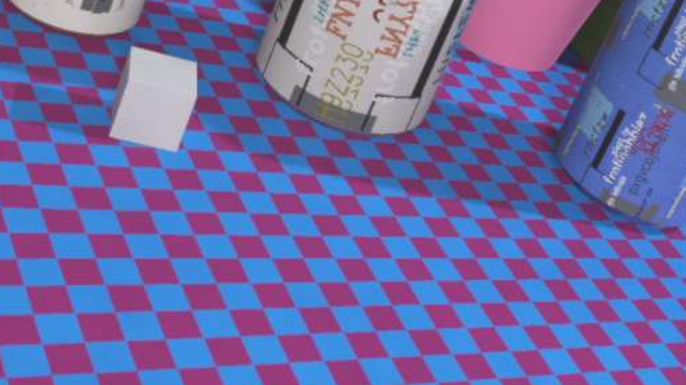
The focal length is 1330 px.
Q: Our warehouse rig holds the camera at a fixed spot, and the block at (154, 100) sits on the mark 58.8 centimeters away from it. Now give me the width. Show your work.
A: Distance = 58.8 cm (from the question)
Endpoints: (116, 90), (191, 109)
Size in the image = √((191 − 116)² + (109 − 90)²) = 77 px
Actual size = distance × size in the image / focal length = 58.8 × 77 / 1330 = 3.4 cm
